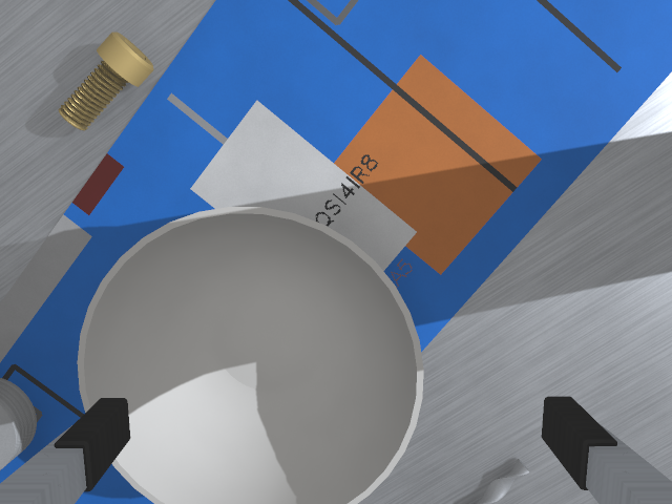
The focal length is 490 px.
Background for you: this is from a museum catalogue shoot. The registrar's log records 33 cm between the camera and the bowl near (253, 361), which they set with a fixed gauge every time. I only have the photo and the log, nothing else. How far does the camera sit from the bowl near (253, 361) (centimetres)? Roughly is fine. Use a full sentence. In camera coordinates, the bowl near (253, 361) has a depth of 33 cm.
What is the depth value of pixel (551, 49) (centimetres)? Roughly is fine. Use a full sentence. The camera sees pixel (551, 49) at a depth of 30 cm.
